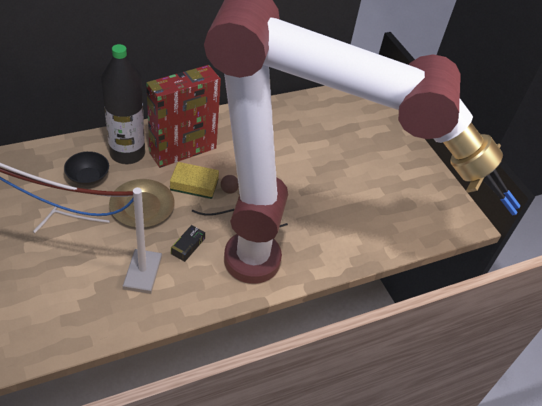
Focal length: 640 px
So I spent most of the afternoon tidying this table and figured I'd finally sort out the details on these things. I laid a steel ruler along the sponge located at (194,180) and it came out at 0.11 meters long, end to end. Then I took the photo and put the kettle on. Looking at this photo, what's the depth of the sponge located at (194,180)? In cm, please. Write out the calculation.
True size = 11.0 cm (from the question)
Endpoints: (172, 175), (216, 184)
Size in pixels = sqrt((216 - 172)**2 + (184 - 175)**2) = 45 px
Depth = focal length * true size / size in pixels = 640 * 11.0 / 45 = 156.4 cm
